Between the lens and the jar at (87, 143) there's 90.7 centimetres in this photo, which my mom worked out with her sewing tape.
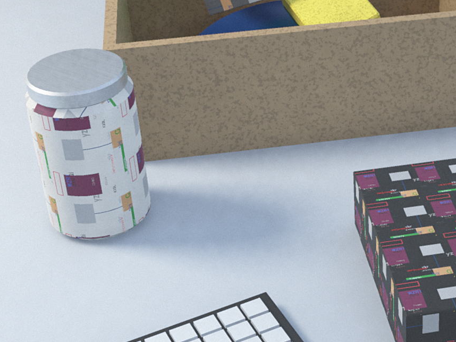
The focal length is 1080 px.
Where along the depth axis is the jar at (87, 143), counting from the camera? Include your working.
Distance = 90.7 cm, as given
So the depth is 90.7 cm.
